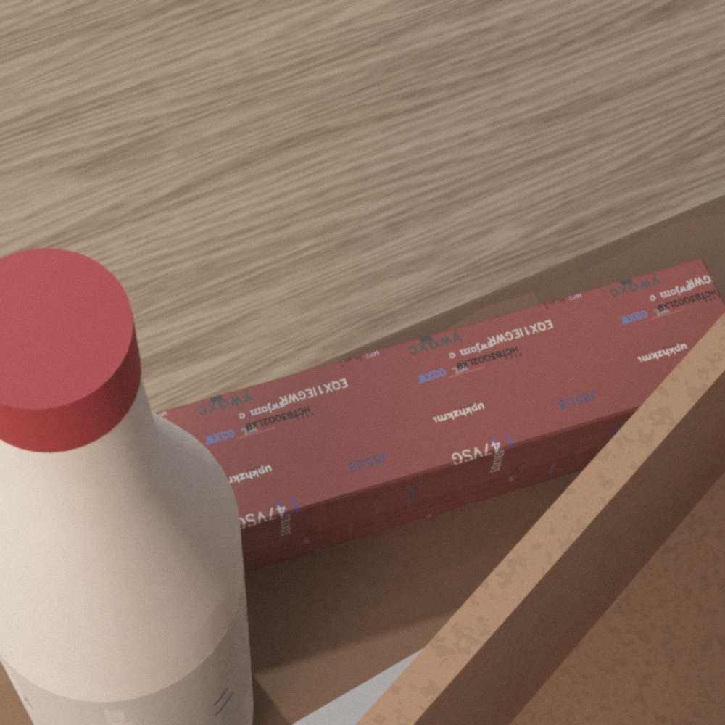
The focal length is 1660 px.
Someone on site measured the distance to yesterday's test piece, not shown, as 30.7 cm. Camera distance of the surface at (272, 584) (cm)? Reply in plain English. It's about 49.6 cm away.
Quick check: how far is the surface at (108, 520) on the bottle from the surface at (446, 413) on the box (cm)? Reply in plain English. Straight line: 18.8 cm.
